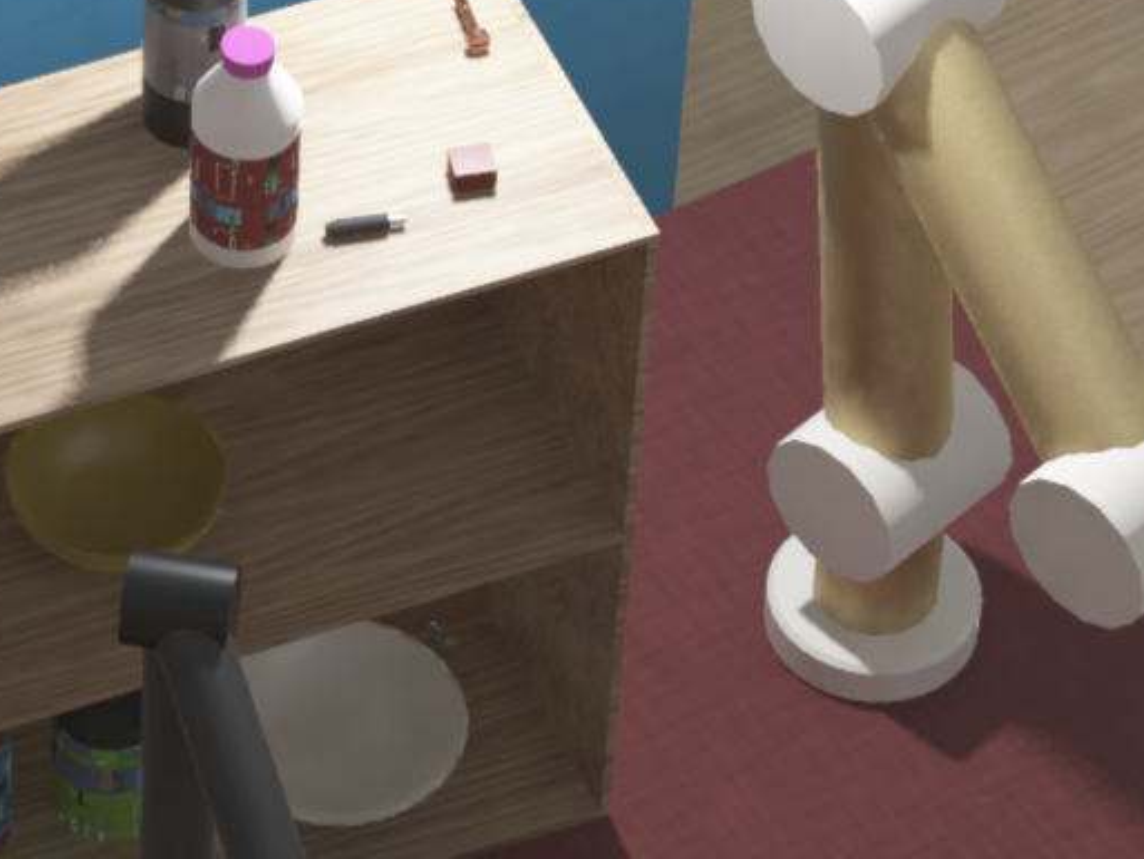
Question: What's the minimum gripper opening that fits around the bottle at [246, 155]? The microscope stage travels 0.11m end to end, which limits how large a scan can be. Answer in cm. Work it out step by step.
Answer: Distance ≈ 448.8 cm
Edge pixels: (192, 146), (299, 146)
Apparent size = 299 - 192 = 107 px
Focal length ≈ 7890 px
Actual size = distance × apparent size / focal length = 448.8 × 107 / 7890 = 6.1 cm
